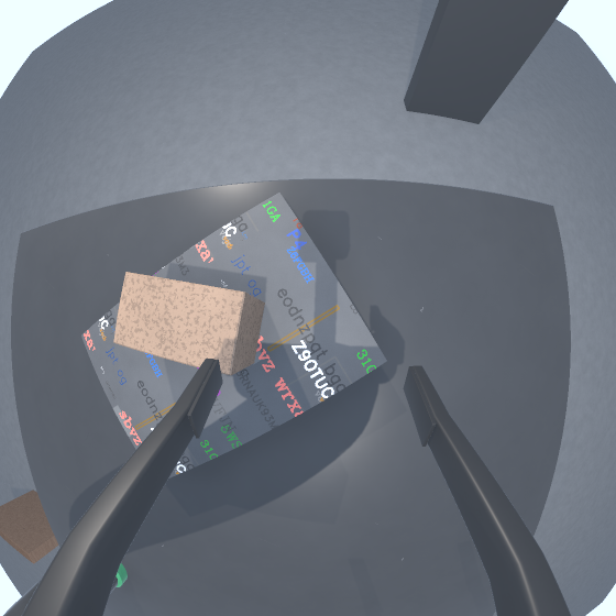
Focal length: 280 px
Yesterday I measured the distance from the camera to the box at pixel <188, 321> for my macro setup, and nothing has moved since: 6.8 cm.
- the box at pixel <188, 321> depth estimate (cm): 6.8
